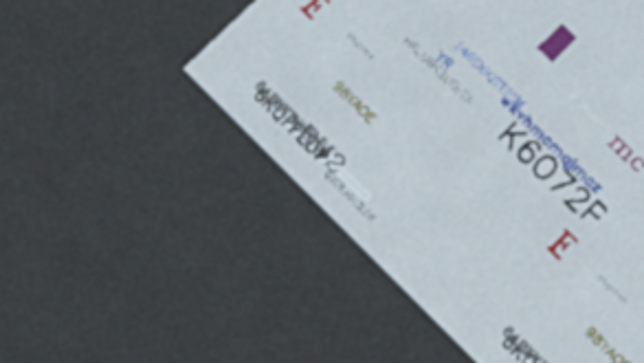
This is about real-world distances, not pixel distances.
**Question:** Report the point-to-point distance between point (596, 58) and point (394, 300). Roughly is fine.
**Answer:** 0.08 metres

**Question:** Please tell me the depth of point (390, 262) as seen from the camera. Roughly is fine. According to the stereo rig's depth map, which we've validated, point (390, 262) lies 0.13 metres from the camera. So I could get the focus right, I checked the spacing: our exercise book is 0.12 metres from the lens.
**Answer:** According to the information above, 0.13 metres.

